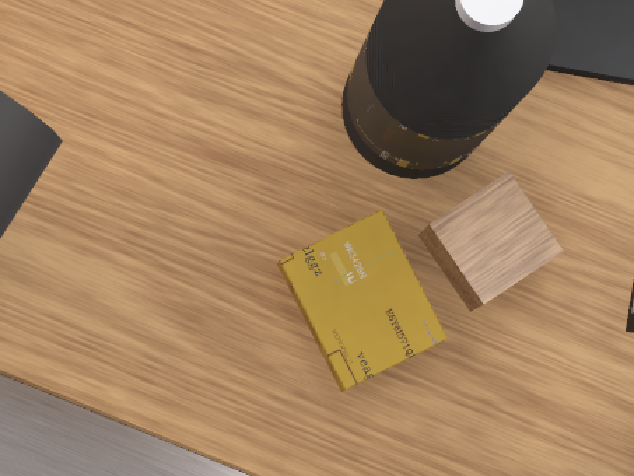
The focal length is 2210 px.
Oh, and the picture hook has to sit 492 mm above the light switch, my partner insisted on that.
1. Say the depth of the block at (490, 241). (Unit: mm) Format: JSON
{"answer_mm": 1277}
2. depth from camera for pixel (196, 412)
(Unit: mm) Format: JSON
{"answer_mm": 1310}
